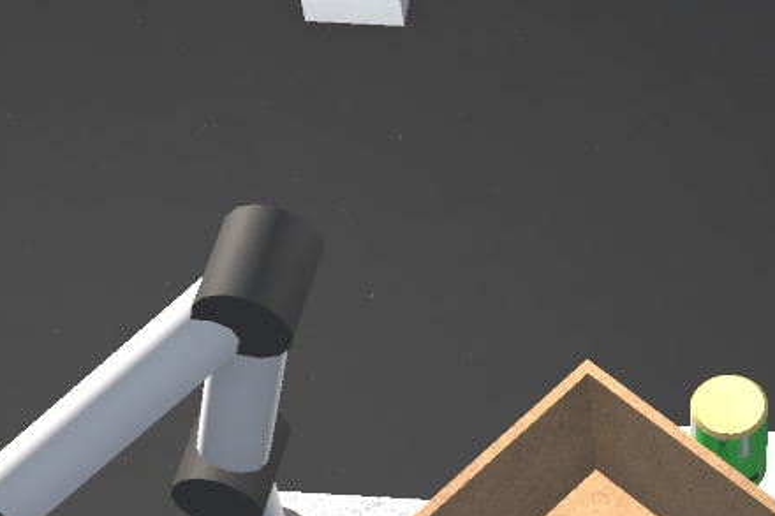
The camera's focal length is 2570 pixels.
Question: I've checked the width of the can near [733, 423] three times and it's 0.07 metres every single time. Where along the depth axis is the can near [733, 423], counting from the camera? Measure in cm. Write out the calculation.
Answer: Physical size = 7.0 cm, as given
Edges: (691, 430), (767, 430)
Size in pixels = 767 - 691 = 76 px
Depth = focal length × physical size / size in pixels = 2570 × 7.0 / 76 = 236.7 cm
